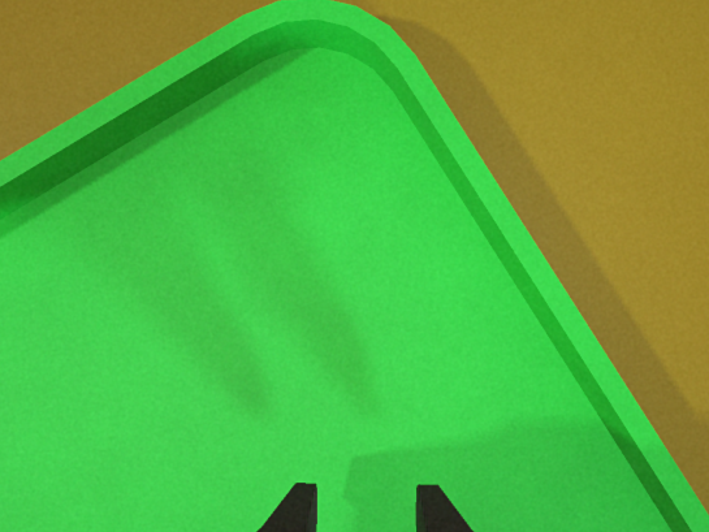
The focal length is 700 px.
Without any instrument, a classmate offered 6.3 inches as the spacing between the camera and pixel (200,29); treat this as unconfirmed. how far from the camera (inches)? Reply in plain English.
Roughly 7.3 inches from the viewpoint.

